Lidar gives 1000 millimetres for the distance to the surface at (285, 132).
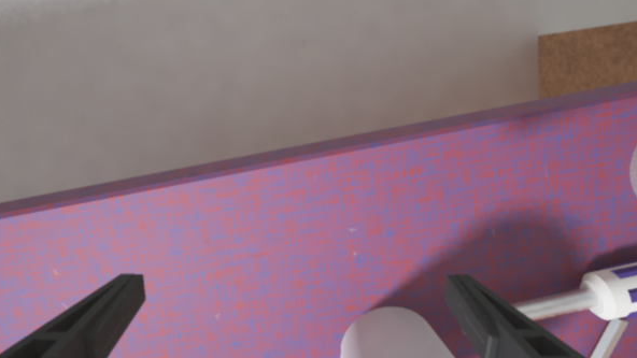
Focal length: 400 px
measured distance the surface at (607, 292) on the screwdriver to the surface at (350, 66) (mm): 864
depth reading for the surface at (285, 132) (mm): 1000
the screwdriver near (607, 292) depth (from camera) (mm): 166
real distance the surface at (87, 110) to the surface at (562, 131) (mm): 1040
